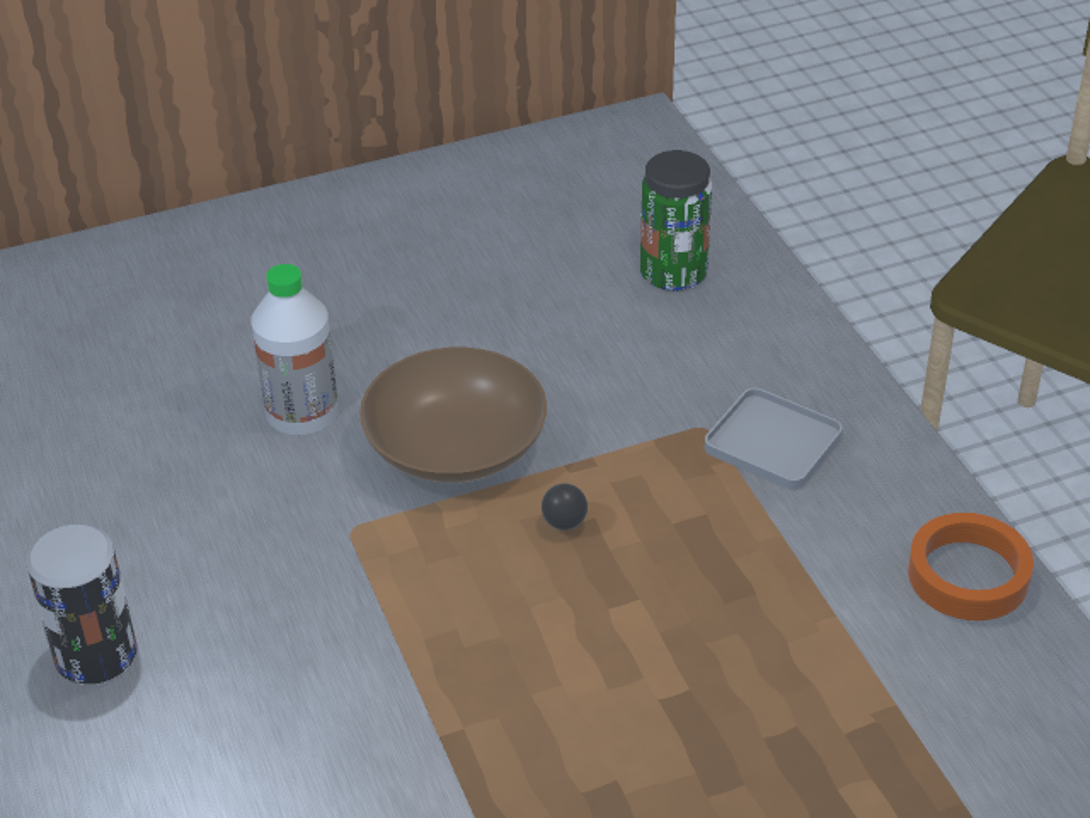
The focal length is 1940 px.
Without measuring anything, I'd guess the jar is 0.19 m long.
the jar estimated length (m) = 0.14
